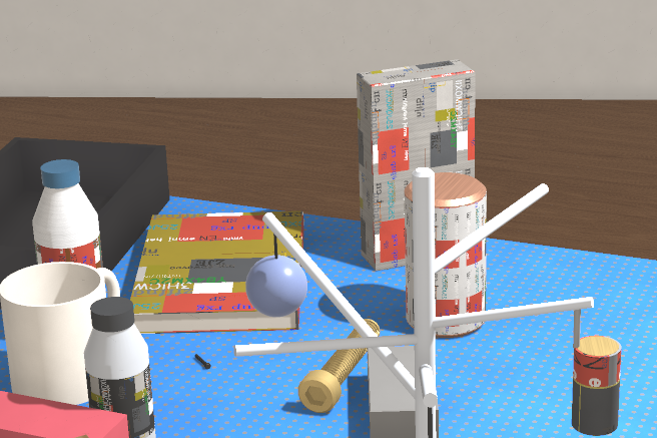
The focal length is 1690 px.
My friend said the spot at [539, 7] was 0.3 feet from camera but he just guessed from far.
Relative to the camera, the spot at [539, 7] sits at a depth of 13.4 feet.
